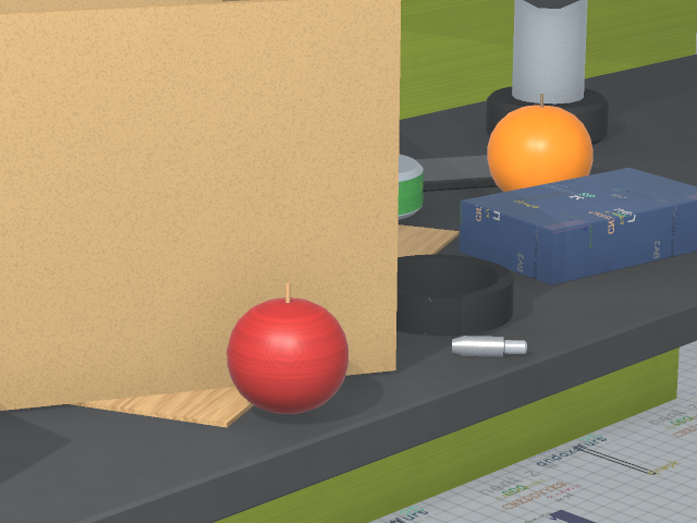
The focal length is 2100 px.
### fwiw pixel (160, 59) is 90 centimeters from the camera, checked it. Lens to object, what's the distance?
90 centimeters

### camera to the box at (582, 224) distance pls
111.4 centimeters

